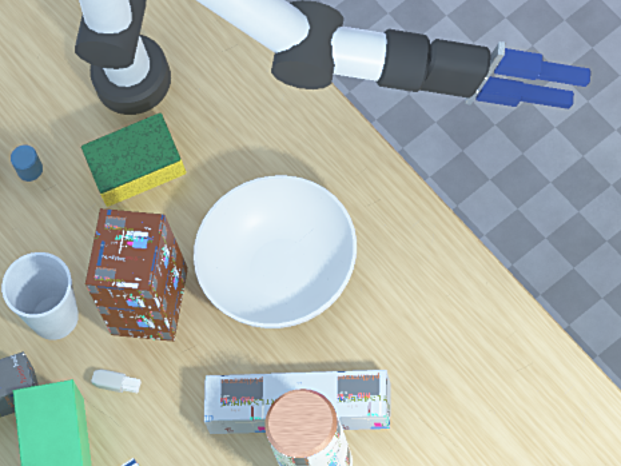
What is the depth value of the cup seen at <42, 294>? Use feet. Somewhere near 10 feet.
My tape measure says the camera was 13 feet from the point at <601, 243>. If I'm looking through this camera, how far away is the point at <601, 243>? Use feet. That's 13 feet.
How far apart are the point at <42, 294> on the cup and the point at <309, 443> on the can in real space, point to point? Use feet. Straight line: 1.2 feet.
